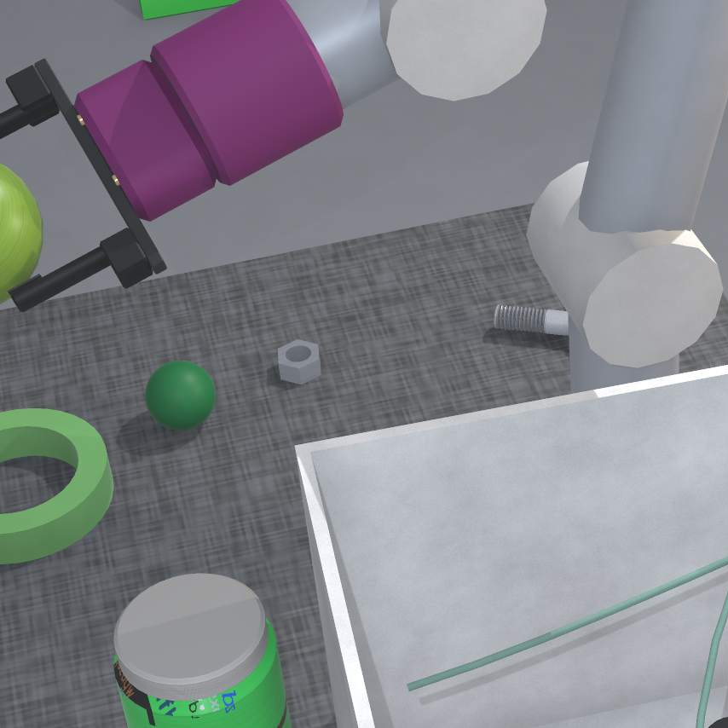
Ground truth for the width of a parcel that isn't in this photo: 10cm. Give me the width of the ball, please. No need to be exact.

Roughly 4cm.

